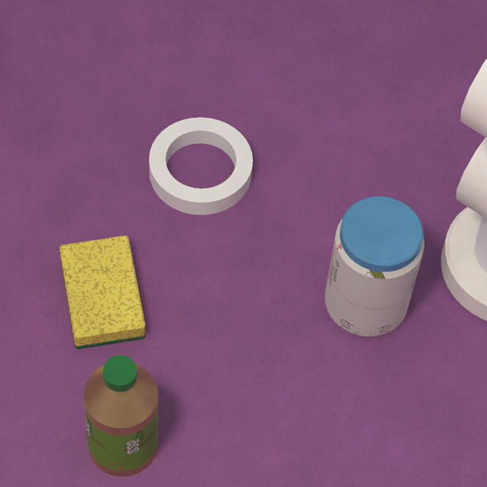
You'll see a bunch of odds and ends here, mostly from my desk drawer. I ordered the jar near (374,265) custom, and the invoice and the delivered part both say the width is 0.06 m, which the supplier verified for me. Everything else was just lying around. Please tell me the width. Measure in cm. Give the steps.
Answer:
Actual size ≈ 6.0 cm, as given
No estimate is needed, so the answer is 6.0 cm.
